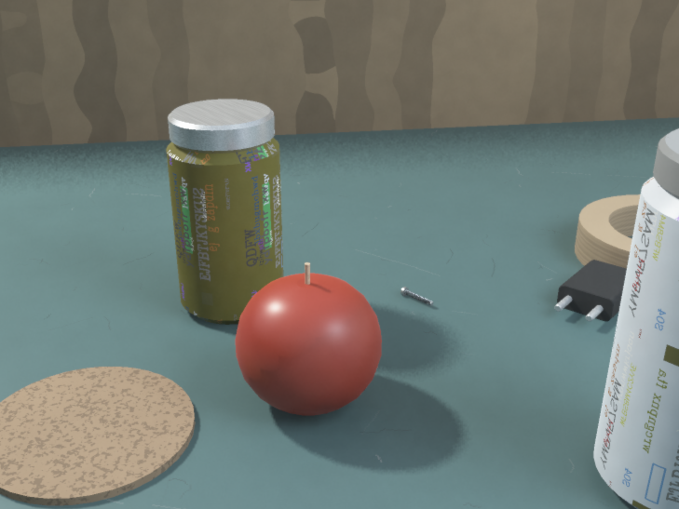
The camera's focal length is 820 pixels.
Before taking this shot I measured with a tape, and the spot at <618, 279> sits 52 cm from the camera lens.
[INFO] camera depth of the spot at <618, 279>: 52 cm
